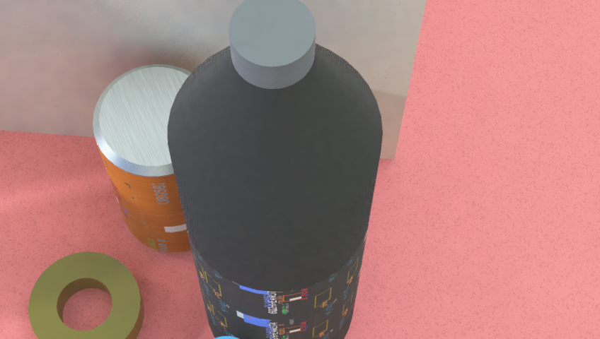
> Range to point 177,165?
Approx. 0.45 m
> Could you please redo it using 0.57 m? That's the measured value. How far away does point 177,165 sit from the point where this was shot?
0.57 m
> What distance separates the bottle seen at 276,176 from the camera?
Approx. 0.539 m
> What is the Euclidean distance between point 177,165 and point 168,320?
Approx. 0.3 m
